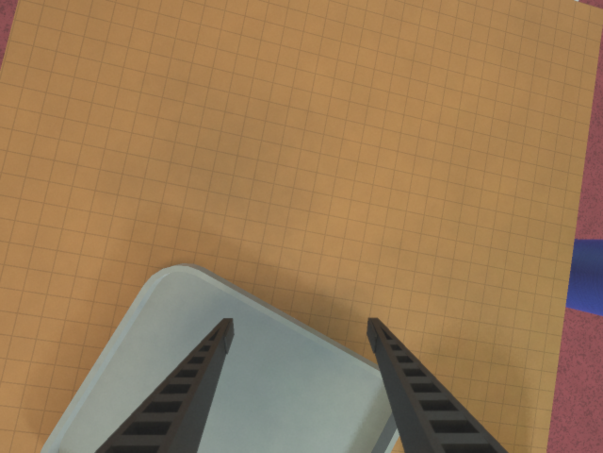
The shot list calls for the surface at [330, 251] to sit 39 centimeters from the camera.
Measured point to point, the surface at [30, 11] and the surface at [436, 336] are 45 centimeters apart.
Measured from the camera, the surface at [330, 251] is 25 centimeters away.
